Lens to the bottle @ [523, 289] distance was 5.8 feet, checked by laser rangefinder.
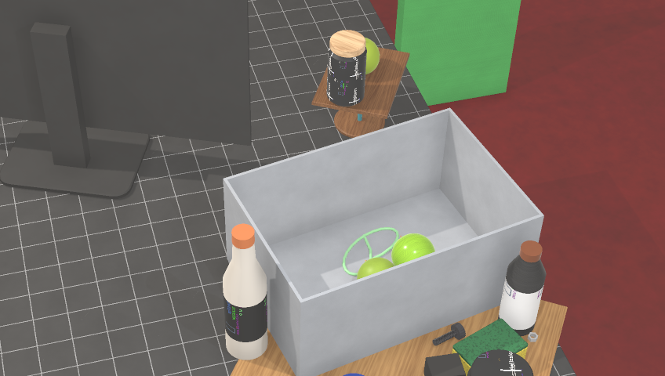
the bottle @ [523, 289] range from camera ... 5.8 feet
